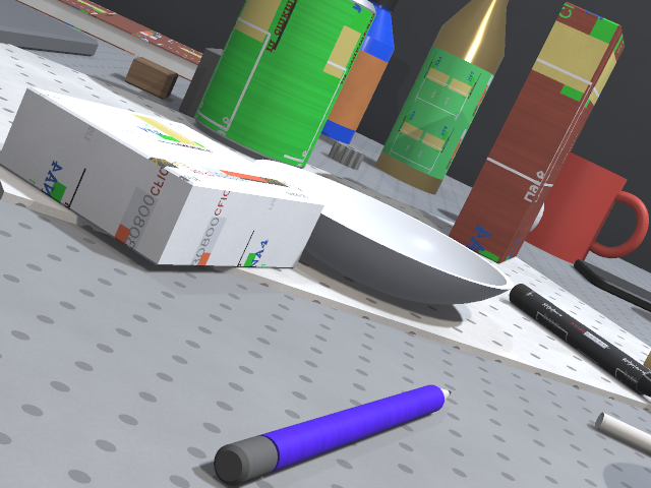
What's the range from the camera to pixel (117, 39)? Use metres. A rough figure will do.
Roughly 0.89m
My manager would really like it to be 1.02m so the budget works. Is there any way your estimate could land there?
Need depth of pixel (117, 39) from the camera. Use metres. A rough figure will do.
Roughly 0.89m
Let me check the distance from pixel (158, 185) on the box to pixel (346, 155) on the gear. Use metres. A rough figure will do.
Roughly 0.52m
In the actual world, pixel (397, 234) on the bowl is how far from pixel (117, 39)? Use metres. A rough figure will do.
Roughly 0.49m
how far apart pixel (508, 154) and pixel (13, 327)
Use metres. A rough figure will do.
Roughly 0.47m
